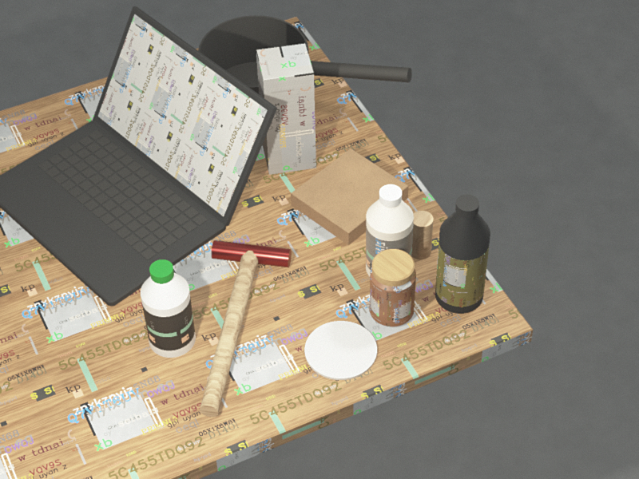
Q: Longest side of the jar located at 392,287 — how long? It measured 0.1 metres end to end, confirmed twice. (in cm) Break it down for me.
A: Real size ~ 10.0 cm (given)
No estimate is needed, so the answer is 10.0 cm.
